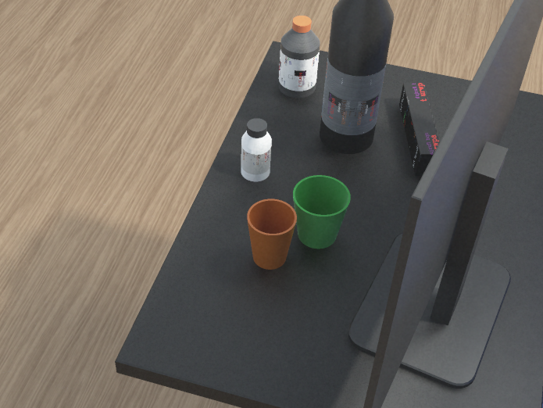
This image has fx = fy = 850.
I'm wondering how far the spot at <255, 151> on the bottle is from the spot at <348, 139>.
16 cm.

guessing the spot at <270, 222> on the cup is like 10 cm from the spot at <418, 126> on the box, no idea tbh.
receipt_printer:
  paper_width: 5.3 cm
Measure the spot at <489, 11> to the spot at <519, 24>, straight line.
260 cm.

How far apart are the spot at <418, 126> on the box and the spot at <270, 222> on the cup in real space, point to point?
31 cm.

